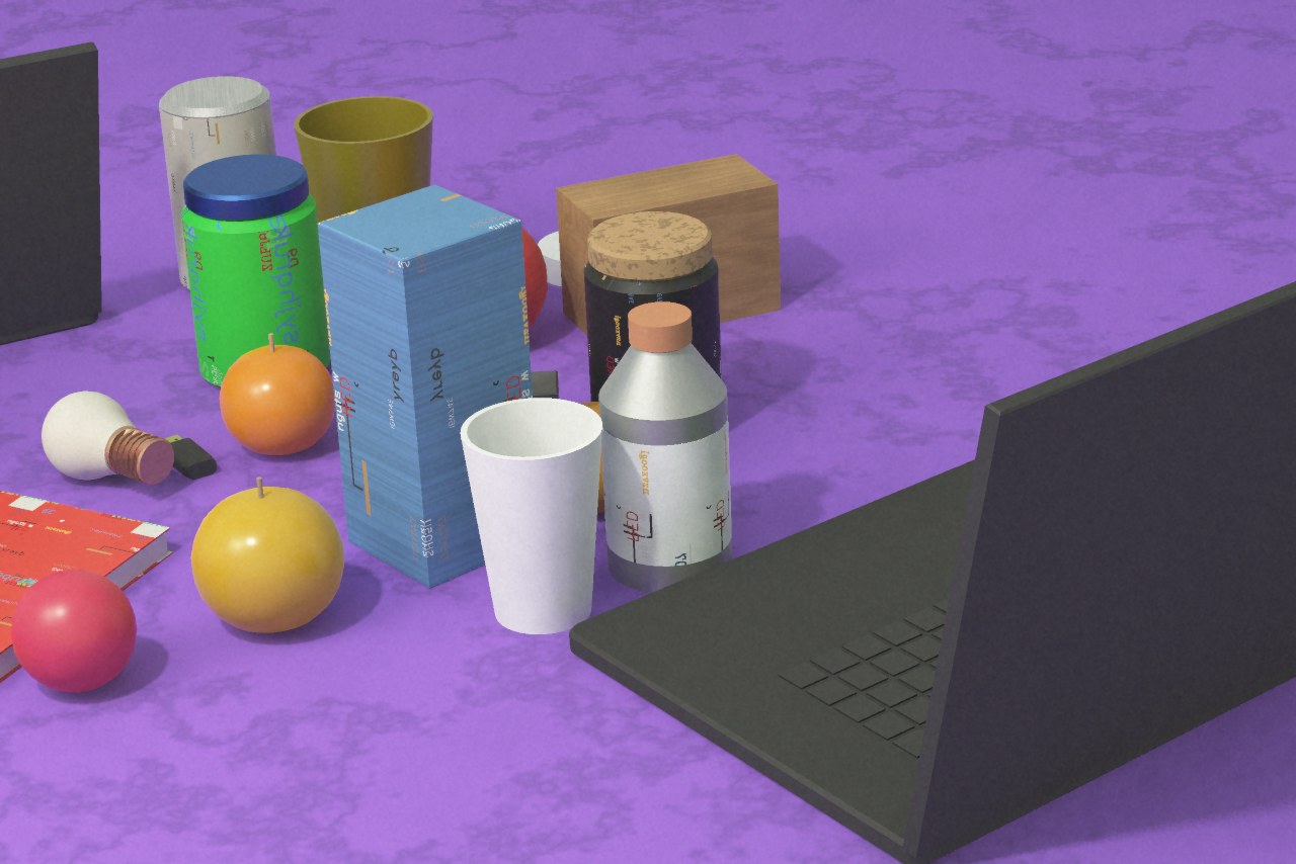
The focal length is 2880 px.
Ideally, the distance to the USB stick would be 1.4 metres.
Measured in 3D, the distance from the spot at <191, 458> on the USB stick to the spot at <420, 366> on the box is 0.22 metres.
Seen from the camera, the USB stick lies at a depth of 1.52 metres.
